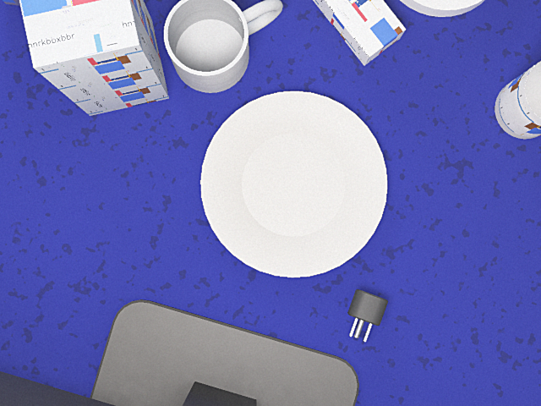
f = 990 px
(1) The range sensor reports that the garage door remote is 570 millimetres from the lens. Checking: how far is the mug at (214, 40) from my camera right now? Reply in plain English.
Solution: Approximately 873 millimetres.
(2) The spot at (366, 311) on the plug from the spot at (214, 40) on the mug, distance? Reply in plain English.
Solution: My estimate is 271 millimetres.
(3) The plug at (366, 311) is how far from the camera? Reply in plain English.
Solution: About 836 millimetres from the camera.
